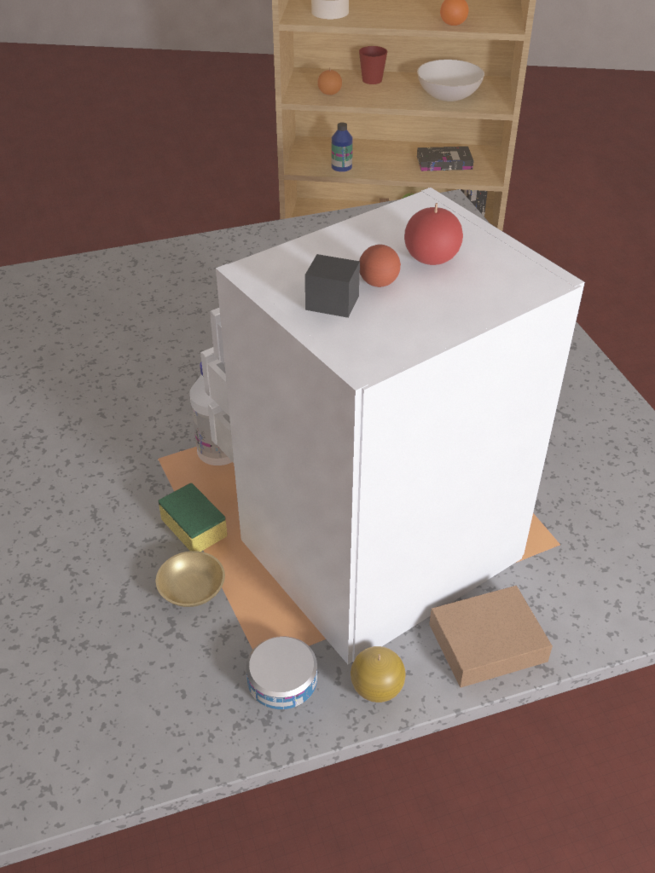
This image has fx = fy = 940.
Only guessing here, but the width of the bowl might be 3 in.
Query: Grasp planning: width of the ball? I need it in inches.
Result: 1.6 in
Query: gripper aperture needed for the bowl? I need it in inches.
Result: 3.5 in
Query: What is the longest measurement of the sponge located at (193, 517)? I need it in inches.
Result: 3.7 in
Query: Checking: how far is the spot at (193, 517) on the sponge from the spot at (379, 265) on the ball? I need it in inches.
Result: 19.6 in
